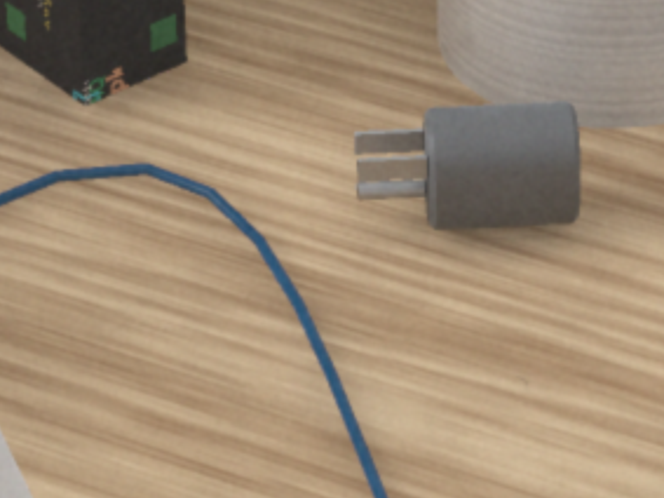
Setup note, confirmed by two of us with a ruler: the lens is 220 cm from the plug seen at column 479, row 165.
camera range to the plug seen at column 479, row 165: 220 cm
